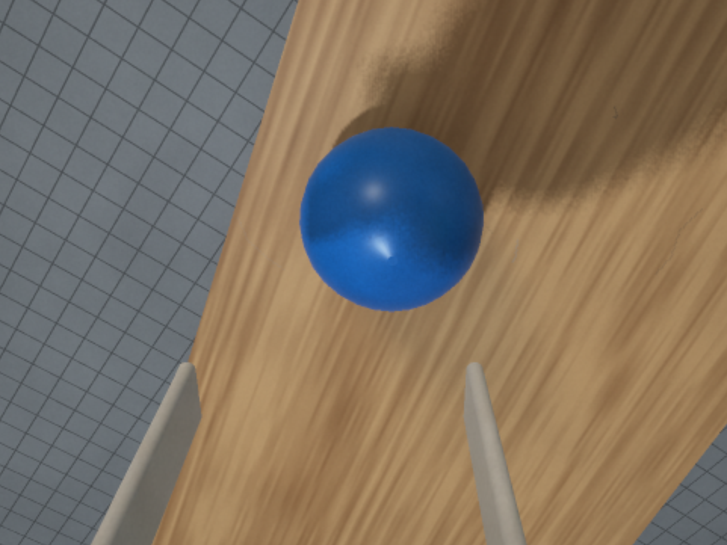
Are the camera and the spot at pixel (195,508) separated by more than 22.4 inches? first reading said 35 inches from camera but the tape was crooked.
No.
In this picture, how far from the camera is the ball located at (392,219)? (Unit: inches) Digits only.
7.2
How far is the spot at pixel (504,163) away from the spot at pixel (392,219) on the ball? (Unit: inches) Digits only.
2.6
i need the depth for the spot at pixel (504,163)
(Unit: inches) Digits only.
9.1
